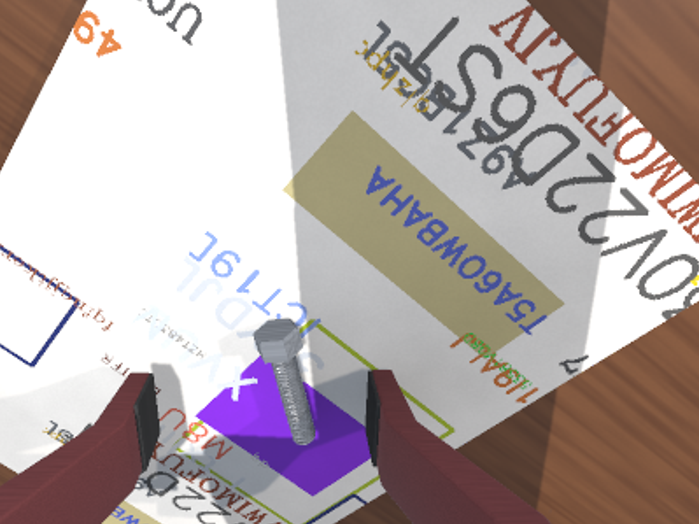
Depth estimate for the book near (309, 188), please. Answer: ~12.3 centimetres.
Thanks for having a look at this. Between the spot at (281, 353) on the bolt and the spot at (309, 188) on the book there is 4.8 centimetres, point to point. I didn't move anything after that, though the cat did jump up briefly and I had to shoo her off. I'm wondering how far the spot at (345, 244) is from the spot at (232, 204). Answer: ~3.4 centimetres.
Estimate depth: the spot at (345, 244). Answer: ~13.1 centimetres.
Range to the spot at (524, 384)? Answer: ~15.1 centimetres.
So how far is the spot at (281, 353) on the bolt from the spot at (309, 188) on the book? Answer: 4.8 centimetres.
